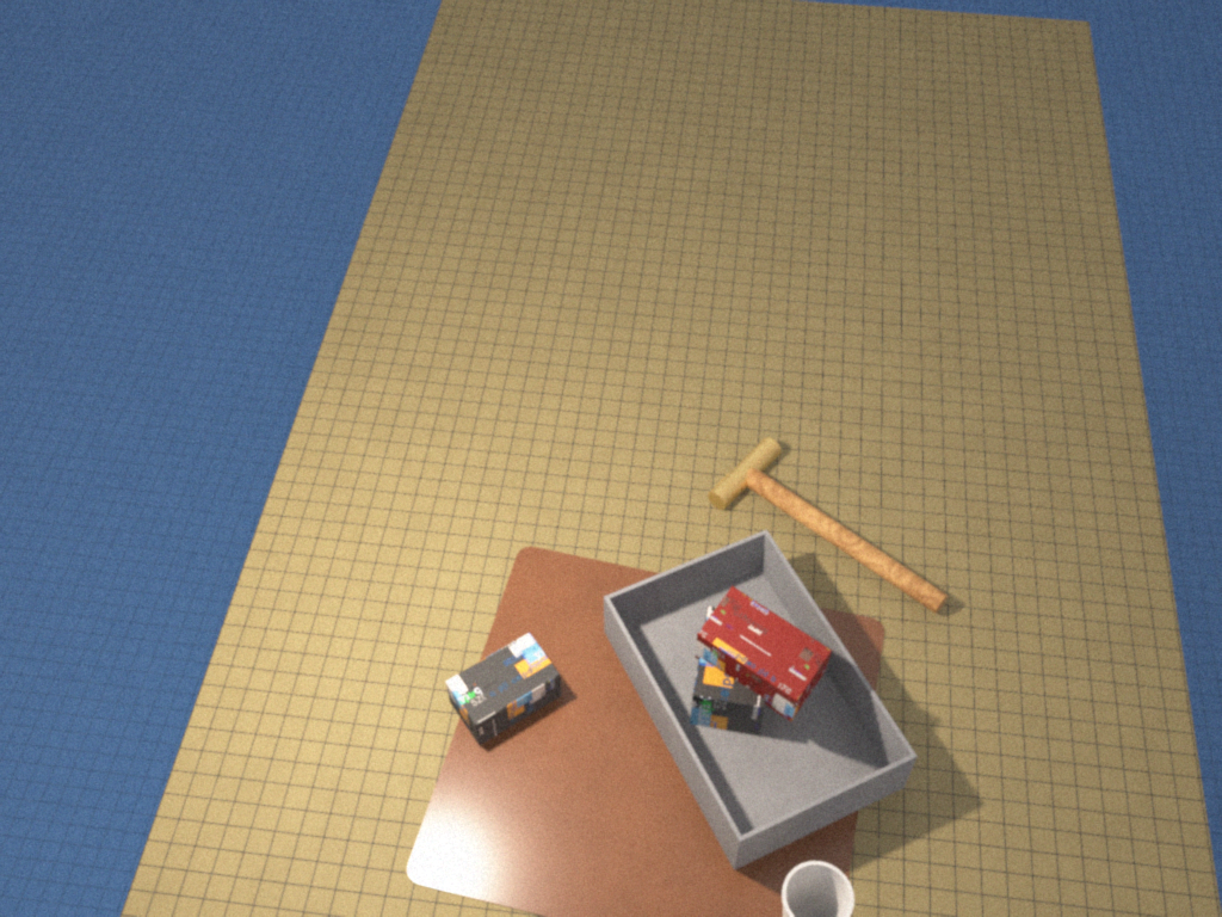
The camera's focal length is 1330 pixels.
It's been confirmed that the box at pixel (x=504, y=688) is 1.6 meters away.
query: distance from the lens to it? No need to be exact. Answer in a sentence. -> The distance between the lens and the box at pixel (x=504, y=688) is 1.6 meters.
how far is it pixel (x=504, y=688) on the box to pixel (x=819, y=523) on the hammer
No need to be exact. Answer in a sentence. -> Between pixel (x=504, y=688) on the box and pixel (x=819, y=523) on the hammer, the distance is 0.5 meters.
